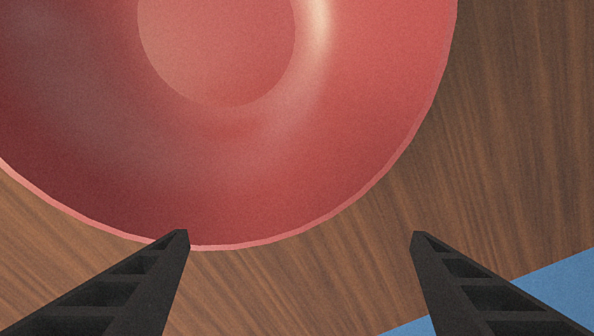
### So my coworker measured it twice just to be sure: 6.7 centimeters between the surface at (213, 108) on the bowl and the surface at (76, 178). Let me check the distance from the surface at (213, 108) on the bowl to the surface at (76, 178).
6.7 centimeters.

